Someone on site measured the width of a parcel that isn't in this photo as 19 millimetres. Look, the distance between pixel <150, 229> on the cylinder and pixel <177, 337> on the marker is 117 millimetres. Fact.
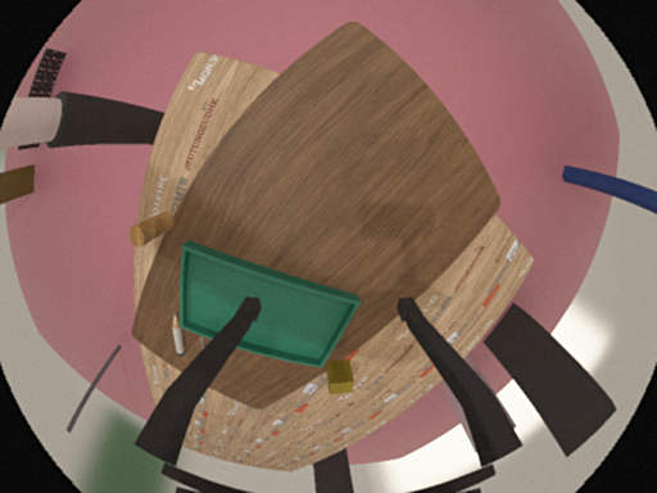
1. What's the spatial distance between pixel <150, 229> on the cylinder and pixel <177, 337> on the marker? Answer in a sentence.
I get 117 millimetres.
